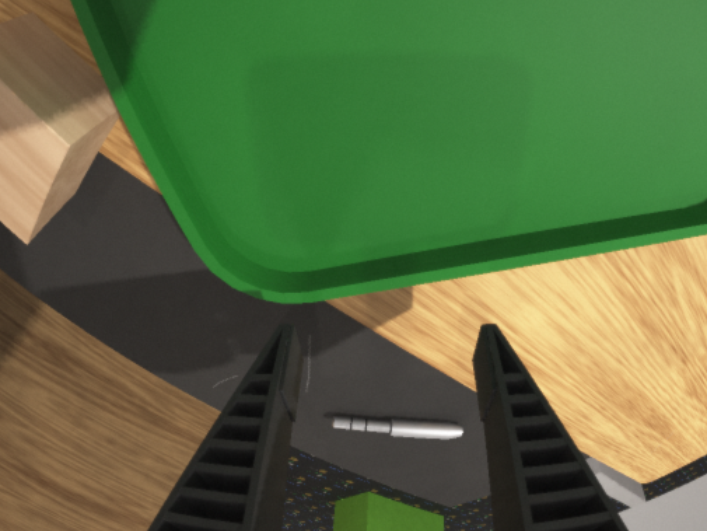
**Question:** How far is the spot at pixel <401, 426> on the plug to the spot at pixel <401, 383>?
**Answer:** 30 millimeters

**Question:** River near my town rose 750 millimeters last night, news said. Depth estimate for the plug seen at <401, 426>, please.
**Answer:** 201 millimeters

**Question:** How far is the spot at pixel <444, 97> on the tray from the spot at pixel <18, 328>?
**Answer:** 513 millimeters

